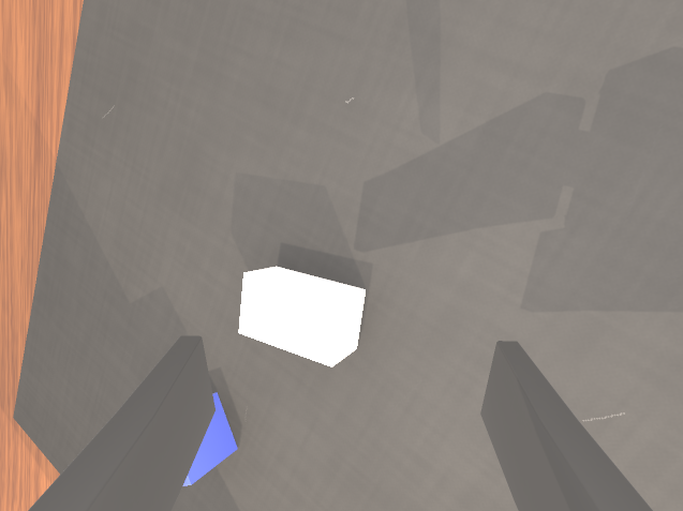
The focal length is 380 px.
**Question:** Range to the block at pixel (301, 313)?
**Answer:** Somewhere near 0.14 m.

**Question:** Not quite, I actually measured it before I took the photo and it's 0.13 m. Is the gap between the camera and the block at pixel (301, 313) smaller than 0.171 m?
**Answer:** Yep.

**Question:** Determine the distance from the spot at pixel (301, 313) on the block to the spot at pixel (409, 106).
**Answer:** I get 0.078 m.

